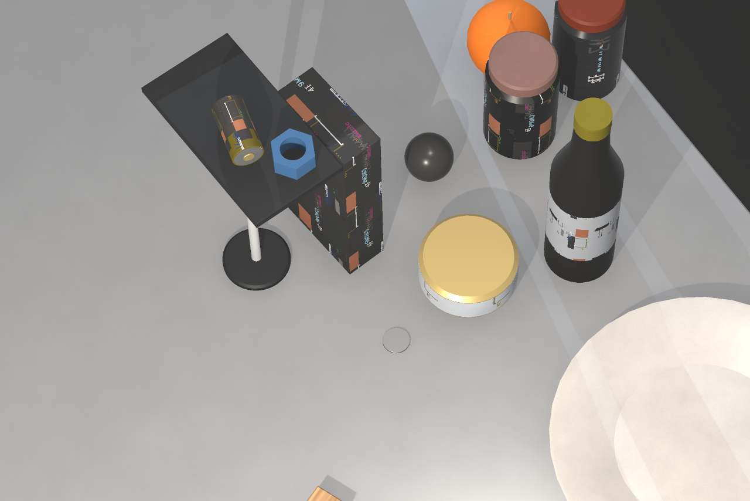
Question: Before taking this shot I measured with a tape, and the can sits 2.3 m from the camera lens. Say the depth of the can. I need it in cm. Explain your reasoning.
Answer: Distance = 230.0 cm, as given
There's nothing to calculate: the depth is 230.0 cm.
